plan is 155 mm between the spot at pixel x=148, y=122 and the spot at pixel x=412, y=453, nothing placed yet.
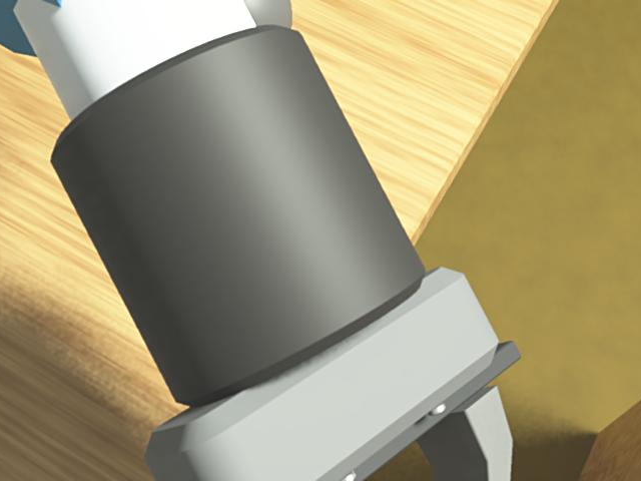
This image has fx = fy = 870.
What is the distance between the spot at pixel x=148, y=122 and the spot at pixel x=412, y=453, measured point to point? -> 932 mm
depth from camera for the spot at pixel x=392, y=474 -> 1056 mm
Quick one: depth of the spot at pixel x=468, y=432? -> 237 mm
